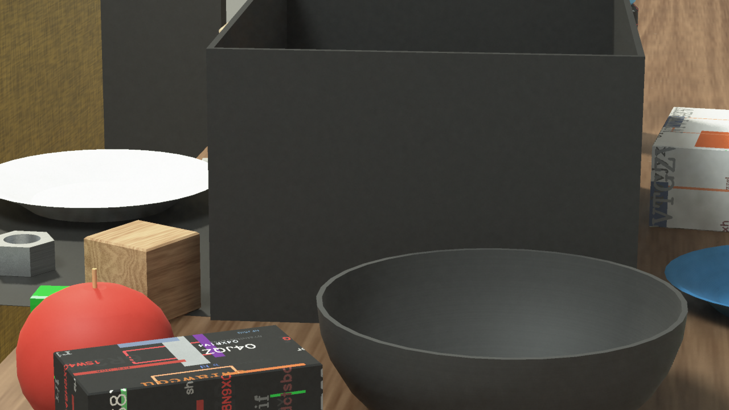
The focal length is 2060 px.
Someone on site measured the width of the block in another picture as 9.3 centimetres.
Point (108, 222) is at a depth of 149.3 centimetres.
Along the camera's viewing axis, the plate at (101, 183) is 158.7 centimetres out.
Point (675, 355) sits 104.5 centimetres from the camera.
